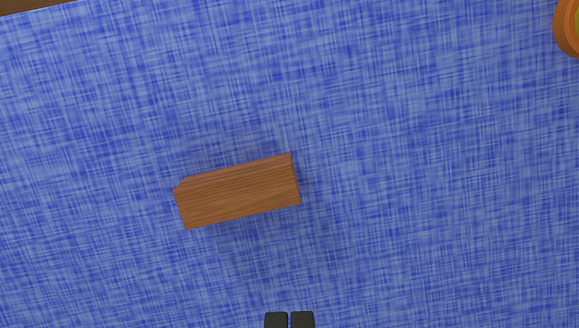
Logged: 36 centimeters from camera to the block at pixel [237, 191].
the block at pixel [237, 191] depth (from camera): 36 centimeters.
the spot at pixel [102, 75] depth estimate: 38.1 centimeters.
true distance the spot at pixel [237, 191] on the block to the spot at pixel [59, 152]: 21.5 centimeters.
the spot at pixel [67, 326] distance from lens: 45.3 centimeters.
